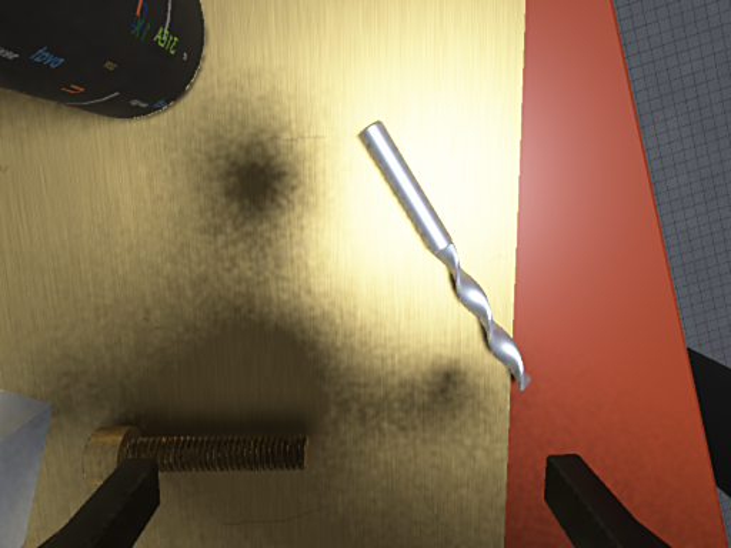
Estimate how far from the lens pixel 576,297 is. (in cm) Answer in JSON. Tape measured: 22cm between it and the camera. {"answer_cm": 22}
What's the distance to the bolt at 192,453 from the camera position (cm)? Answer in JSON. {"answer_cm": 21.3}
